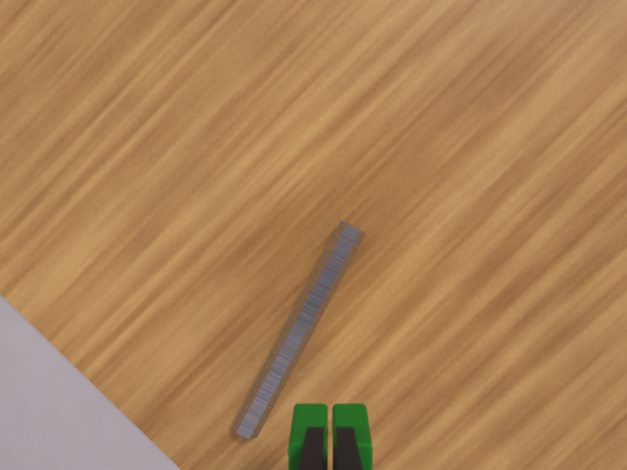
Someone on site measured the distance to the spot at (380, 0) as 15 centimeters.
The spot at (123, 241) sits 15.7 centimeters from the camera.
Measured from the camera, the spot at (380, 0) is 15 centimeters away.
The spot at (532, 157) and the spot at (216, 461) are 11 centimeters apart.
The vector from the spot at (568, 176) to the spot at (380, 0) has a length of 6.2 centimeters.
